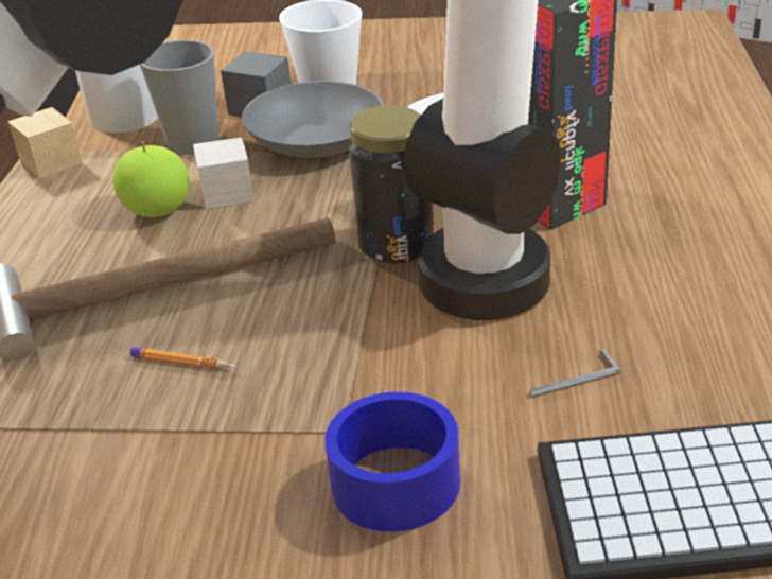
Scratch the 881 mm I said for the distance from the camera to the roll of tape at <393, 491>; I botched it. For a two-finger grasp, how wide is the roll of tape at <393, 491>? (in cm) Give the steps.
Depth: about 77.4 cm
Opposite edges: (329, 468), (458, 454)
Span in pixels = sqrt((458 - 329)^2 + (468 - 454)^2) = 130 px
Focal length: about 1140 px
Actual span = depth * span in pixels / focal length = 77.4 * 130 / 1140 = 8.8 cm
